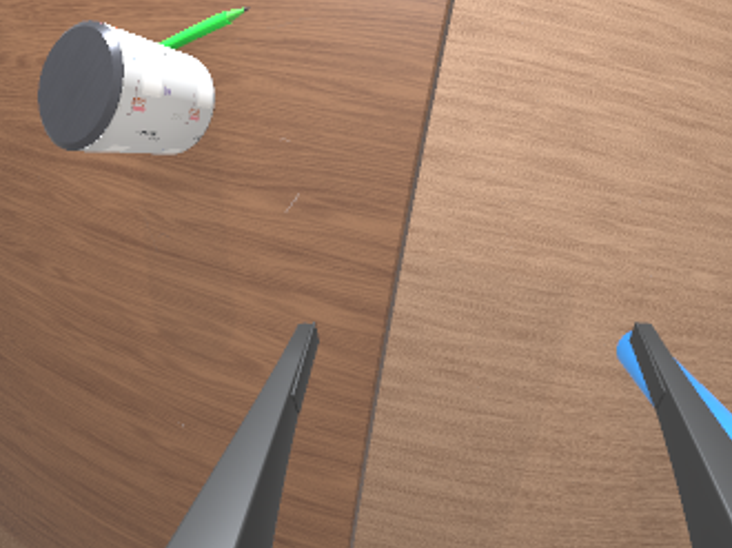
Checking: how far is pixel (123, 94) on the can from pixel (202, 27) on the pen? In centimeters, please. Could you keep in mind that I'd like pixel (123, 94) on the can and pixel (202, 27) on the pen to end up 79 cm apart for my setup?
I'd say 11.2 cm.
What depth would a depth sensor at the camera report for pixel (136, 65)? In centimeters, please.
Depth: 23 cm.
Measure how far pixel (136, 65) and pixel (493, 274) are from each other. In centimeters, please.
Roughly 85.4 cm.
